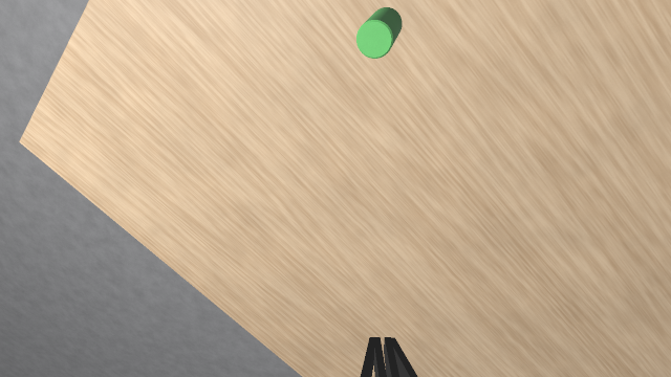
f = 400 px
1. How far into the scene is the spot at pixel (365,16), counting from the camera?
360 mm
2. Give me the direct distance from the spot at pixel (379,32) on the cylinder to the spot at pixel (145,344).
2287 mm
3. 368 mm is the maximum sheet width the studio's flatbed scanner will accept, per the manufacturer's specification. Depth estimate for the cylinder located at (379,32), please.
303 mm
